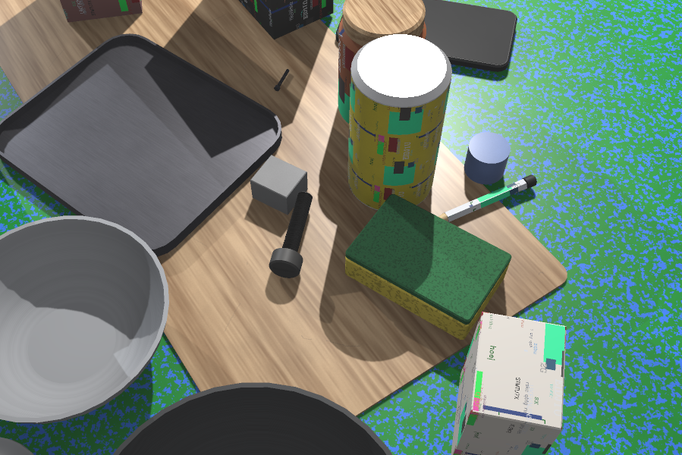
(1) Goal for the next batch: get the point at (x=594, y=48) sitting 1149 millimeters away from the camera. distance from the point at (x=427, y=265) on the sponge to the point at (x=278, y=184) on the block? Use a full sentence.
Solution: The 3D distance between the point at (x=427, y=265) on the sponge and the point at (x=278, y=184) on the block comes to 129 millimeters.
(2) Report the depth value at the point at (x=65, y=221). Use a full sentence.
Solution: Seen from the camera, the point at (x=65, y=221) lies at a depth of 534 millimeters.
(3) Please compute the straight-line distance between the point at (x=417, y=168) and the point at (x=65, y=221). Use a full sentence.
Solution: The straight-line distance between the point at (x=417, y=168) and the point at (x=65, y=221) is 249 millimeters.
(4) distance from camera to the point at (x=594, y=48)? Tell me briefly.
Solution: The point at (x=594, y=48) is at a depth of 704 millimeters.
